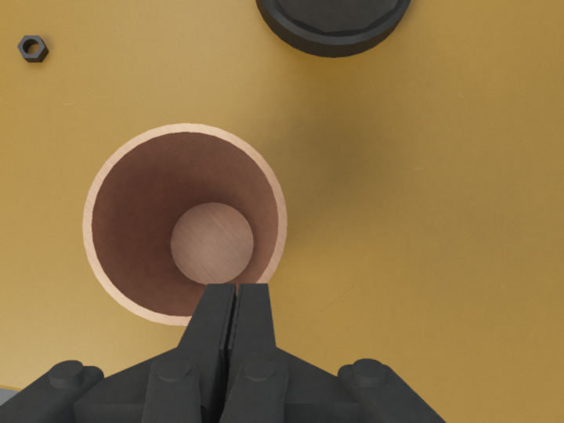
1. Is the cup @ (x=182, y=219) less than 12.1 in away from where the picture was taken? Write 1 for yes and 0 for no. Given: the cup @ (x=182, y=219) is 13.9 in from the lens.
0
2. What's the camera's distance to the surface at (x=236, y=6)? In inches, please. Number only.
14.9
